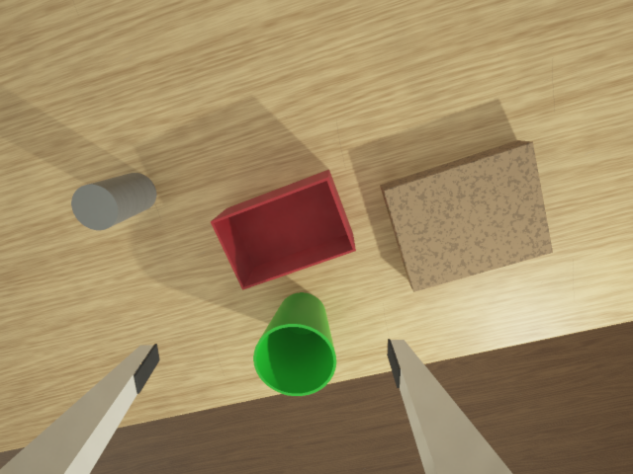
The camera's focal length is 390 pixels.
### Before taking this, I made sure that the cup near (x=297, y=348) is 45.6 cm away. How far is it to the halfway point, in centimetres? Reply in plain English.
Going by the figure you gave, it's 22.8 cm.

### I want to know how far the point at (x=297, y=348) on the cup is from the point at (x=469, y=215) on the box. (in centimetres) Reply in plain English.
The 3D distance between the point at (x=297, y=348) on the cup and the point at (x=469, y=215) on the box comes to 24.3 cm.

